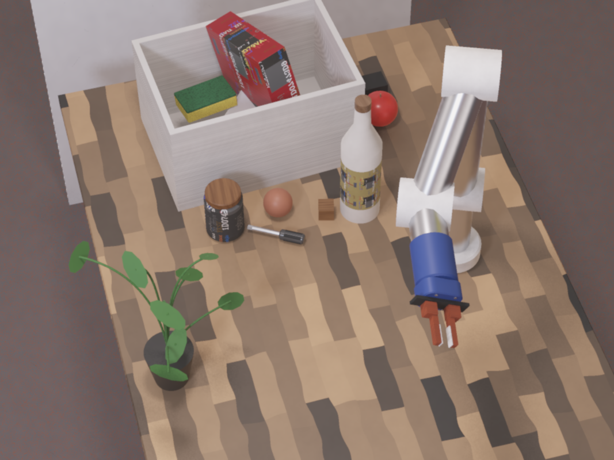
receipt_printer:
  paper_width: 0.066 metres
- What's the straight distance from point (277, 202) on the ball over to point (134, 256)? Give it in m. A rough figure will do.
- 0.5 metres
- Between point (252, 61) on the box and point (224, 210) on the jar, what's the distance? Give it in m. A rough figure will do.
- 0.3 metres
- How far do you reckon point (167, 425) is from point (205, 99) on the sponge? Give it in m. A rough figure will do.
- 0.7 metres
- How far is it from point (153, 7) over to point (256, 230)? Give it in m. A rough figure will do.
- 0.7 metres
